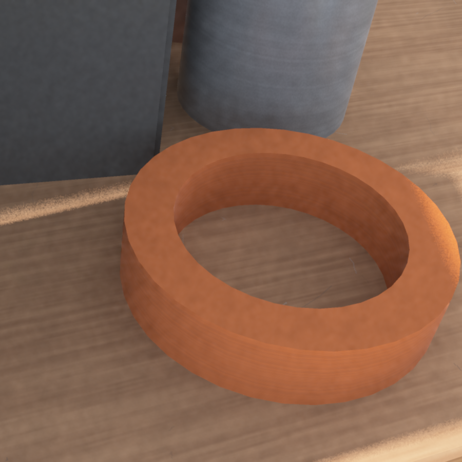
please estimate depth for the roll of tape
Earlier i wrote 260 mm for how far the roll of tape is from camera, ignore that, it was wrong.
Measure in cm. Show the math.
Actual span ≈ 10.0 cm
Endpoints: (124, 211), (441, 319)
Span in pixels = √((441 − 124)² + (319 − 211)²) = 335 px
Focal length ≈ 790 px
Distance from the camera = focal length × actual span ÷ span in pixels = 790 × 10.0 ÷ 335 = 23.6 cm
